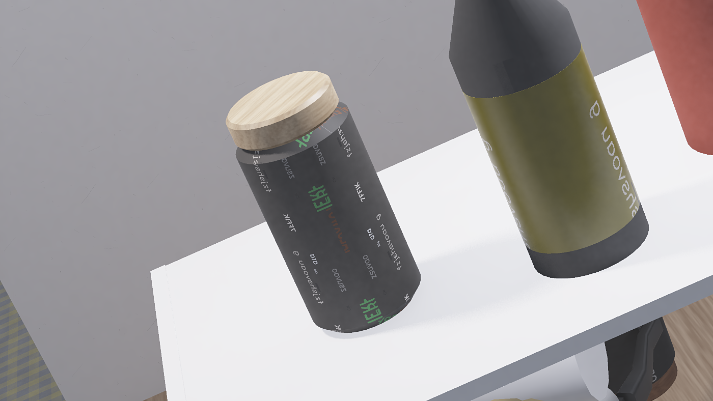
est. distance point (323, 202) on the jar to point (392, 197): 17 cm.
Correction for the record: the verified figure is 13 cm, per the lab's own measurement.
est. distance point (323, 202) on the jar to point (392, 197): 13 cm.
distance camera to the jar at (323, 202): 70.9 cm.
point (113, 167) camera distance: 167.5 cm.
